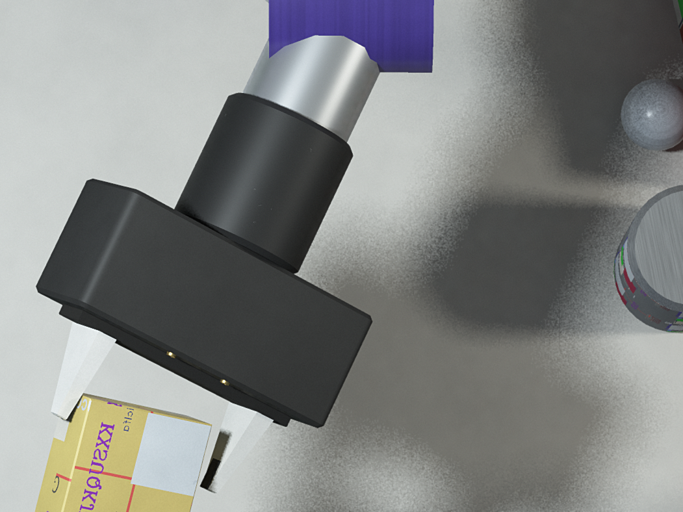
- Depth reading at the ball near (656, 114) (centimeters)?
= 205
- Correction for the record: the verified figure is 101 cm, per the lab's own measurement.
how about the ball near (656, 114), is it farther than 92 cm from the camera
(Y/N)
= Y
